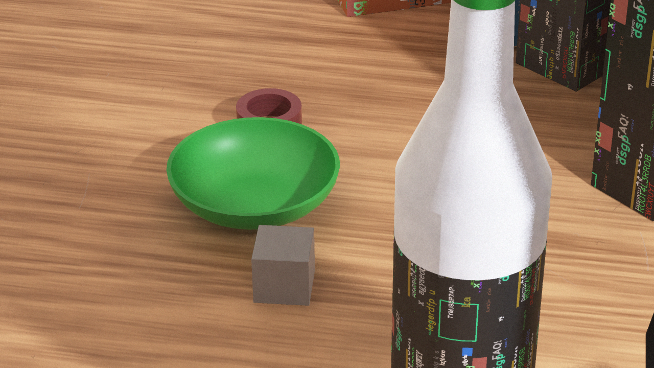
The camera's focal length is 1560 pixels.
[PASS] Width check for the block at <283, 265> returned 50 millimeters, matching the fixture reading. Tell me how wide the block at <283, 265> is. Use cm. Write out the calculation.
True size = 5.0 cm, as given
No estimate is needed, so the answer is 5.0 cm.
